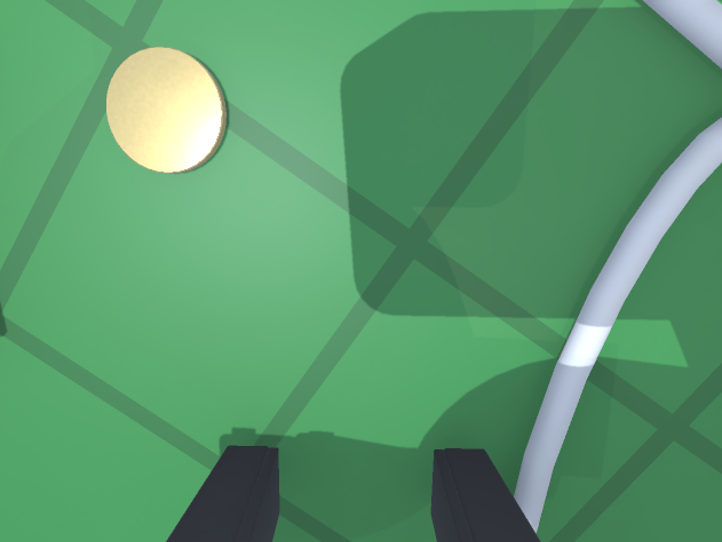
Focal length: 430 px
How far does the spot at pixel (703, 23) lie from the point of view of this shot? 6.3 centimetres.
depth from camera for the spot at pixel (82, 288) 8.2 centimetres.
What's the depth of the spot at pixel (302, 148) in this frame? 7.5 centimetres.
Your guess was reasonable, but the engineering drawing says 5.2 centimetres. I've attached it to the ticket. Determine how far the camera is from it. 5.2 centimetres.
